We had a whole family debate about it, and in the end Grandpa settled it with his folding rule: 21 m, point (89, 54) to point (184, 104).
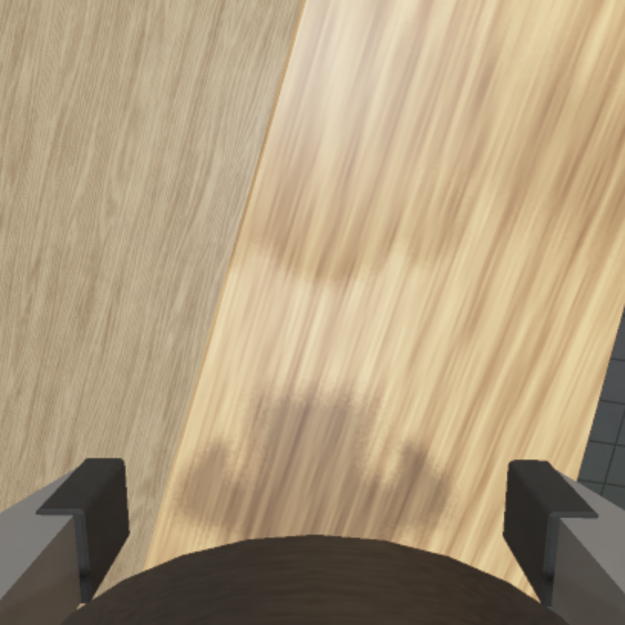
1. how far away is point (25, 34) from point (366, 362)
About 114.9cm.
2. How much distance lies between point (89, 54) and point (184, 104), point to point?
21 m can't be right. It looks like about 21.3cm.
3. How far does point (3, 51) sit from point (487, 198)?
About 117.3cm.
